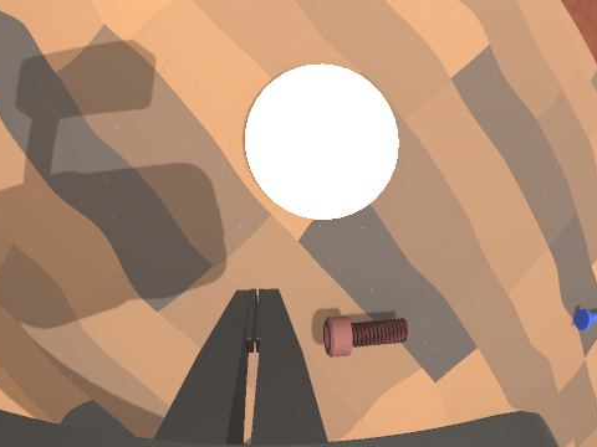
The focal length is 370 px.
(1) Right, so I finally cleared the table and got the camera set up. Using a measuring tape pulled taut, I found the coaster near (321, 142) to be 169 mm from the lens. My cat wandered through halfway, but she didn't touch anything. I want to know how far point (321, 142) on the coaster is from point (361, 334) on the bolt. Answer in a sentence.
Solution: Going straight from point (321, 142) on the coaster to point (361, 334) on the bolt covers 96 mm.
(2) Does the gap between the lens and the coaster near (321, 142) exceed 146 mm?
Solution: Yes
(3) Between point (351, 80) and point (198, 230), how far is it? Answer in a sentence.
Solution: From point (198, 230) to point (351, 80) it is 103 mm.
